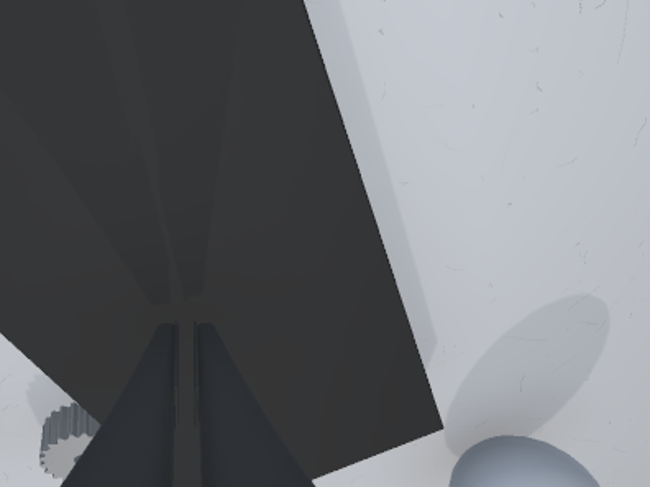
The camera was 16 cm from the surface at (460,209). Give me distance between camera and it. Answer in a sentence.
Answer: The depth is 16 cm.
